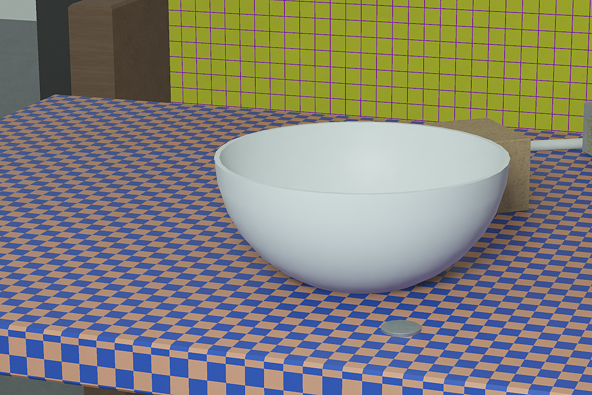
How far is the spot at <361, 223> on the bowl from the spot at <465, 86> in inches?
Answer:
29.8
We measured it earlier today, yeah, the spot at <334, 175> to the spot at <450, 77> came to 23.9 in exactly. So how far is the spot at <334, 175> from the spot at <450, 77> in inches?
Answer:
23.9
